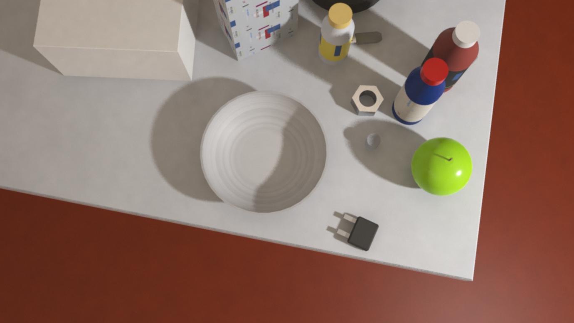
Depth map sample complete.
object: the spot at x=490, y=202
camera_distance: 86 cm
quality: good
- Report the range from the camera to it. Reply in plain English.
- That's given as 86 cm.
